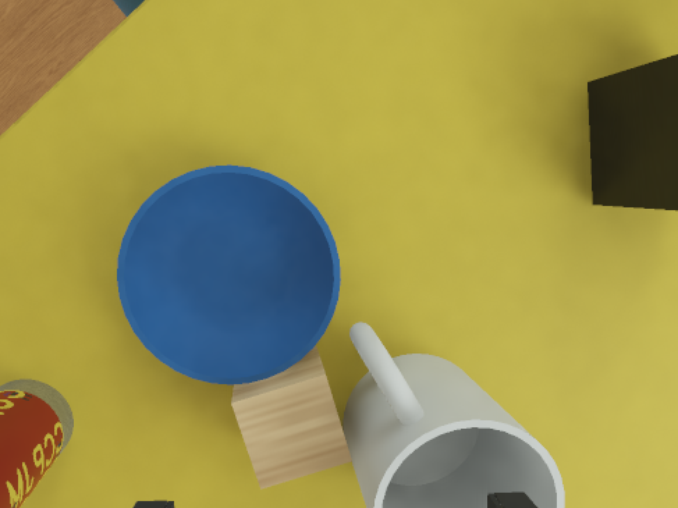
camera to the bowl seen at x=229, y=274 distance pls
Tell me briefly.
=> About 262 mm.
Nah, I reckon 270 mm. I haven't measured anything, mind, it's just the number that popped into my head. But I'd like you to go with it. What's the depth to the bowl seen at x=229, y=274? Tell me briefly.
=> 262 mm from the camera.
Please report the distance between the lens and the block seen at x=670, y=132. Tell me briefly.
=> That's 229 mm.
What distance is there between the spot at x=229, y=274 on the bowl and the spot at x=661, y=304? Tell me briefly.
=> Roughly 220 mm.
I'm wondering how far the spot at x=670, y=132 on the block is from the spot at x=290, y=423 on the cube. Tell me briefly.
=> Somewhere around 190 mm.
